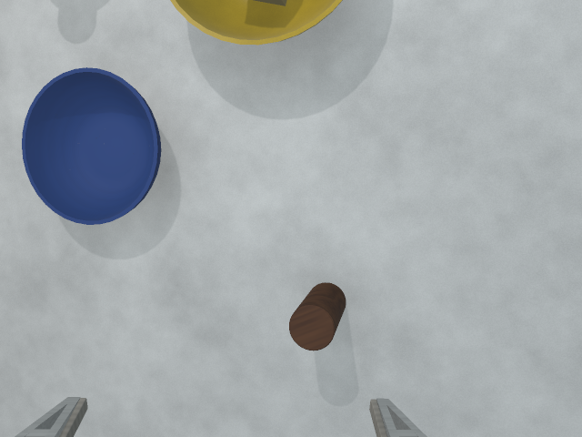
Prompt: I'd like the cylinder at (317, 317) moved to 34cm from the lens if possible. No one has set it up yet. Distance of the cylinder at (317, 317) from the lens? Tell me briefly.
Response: Relative to the camera, the cylinder at (317, 317) sits at a depth of 28cm.

